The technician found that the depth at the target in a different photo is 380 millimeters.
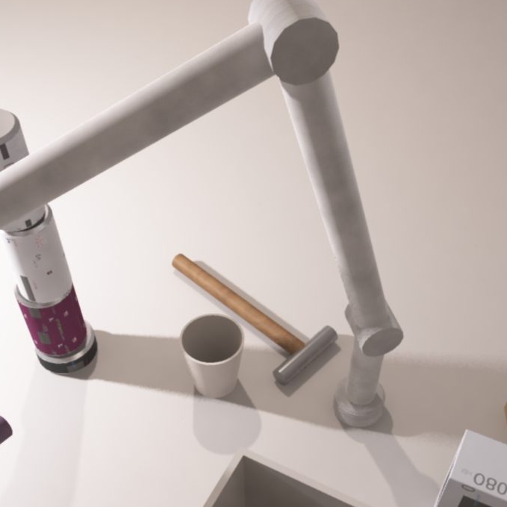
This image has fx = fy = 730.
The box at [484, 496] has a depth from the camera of 750 millimeters.
